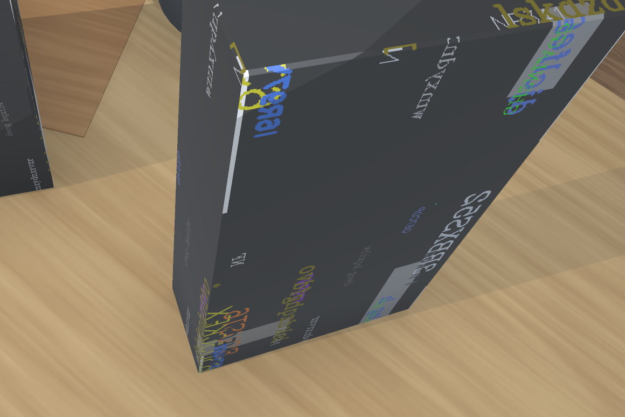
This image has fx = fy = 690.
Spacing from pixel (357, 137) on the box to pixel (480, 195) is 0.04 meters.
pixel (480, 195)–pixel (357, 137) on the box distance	0.04 meters
